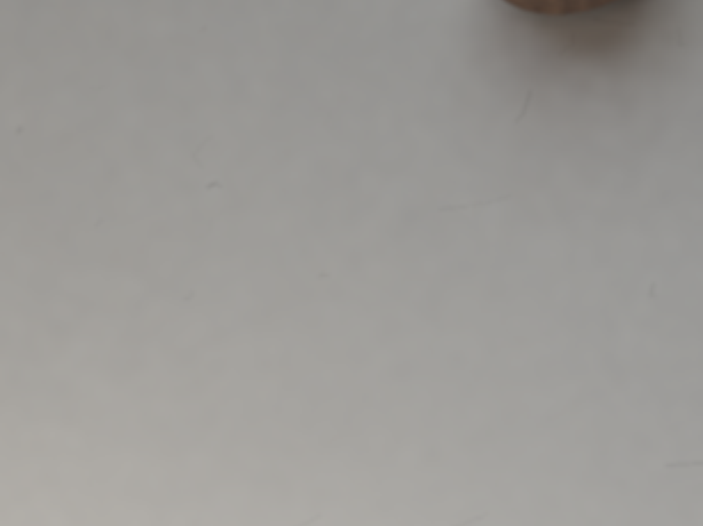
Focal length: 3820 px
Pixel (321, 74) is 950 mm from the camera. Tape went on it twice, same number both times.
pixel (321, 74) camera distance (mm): 950
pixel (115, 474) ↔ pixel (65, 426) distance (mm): 21
